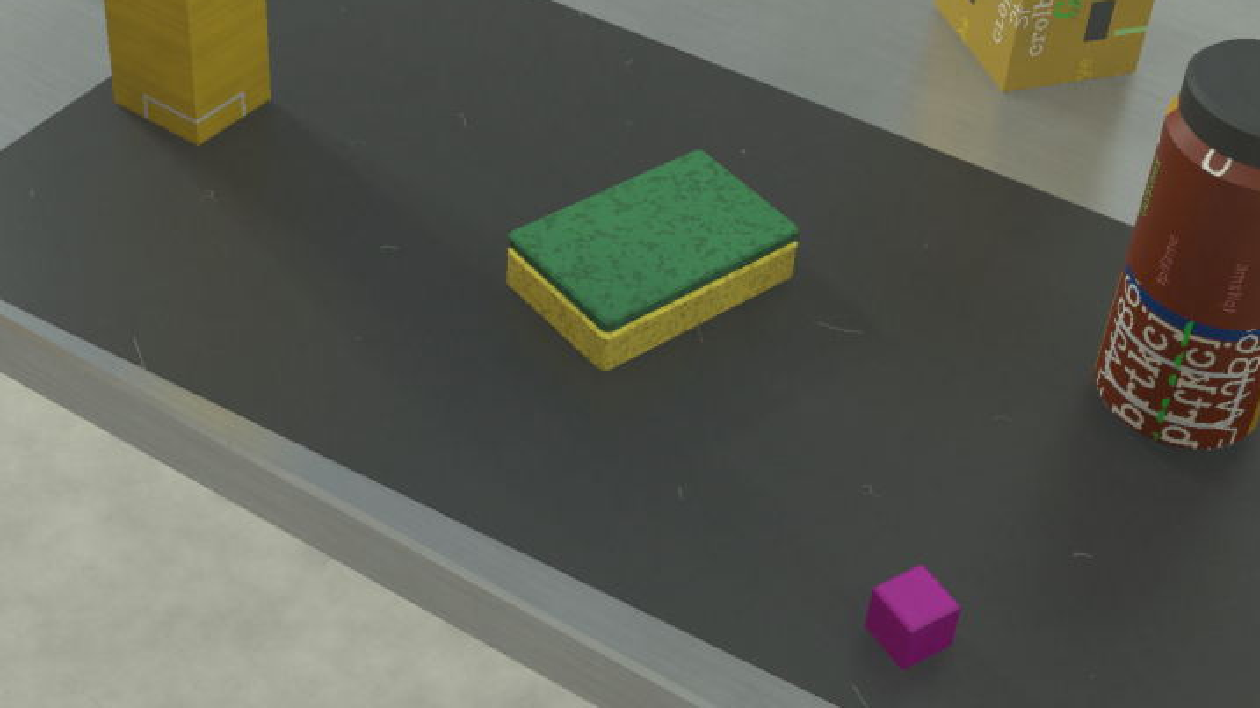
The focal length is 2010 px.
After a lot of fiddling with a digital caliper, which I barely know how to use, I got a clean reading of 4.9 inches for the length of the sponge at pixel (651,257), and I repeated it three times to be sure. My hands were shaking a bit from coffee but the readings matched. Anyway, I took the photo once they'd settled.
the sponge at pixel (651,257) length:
4.9 inches
